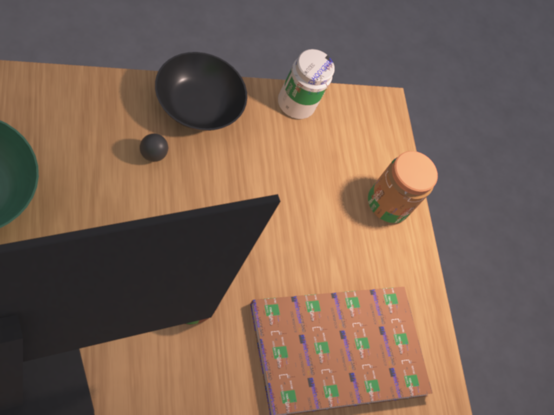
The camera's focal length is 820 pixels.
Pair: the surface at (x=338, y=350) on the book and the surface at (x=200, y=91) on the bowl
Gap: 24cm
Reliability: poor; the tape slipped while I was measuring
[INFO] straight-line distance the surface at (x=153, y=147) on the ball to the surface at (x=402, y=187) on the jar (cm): 37.2
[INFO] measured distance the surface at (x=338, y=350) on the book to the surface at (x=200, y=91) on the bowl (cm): 46.9
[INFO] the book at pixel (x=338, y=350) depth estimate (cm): 115.6
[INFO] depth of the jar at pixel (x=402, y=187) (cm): 120.9
